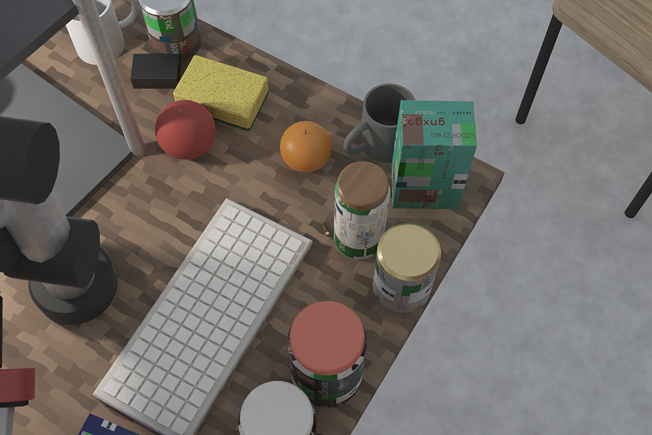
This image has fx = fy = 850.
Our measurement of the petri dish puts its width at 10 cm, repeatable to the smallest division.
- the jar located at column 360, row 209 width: 6.2 cm
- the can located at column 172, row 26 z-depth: 116.7 cm
